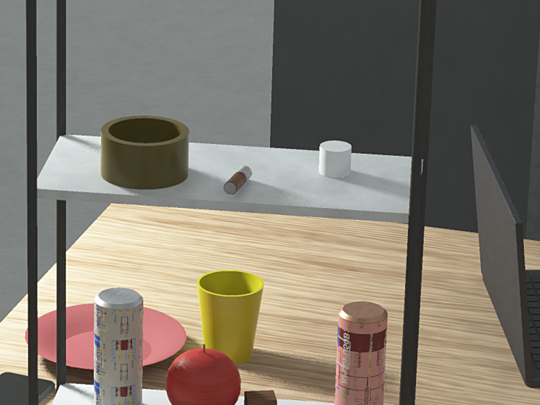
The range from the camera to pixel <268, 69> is 21.8ft.
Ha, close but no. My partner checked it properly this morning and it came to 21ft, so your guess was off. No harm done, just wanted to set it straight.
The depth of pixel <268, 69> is 21ft.
